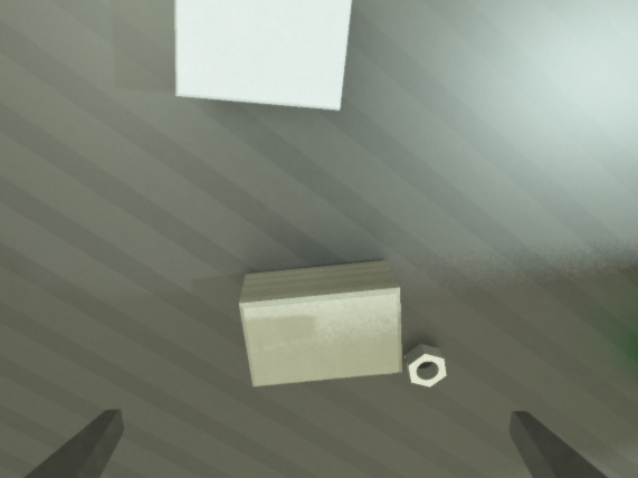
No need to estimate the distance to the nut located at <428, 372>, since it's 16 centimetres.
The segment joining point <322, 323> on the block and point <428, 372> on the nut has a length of 5.2 centimetres.
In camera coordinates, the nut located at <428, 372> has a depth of 16 centimetres.
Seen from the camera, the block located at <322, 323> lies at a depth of 13 centimetres.
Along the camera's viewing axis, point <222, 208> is 13.9 centimetres out.
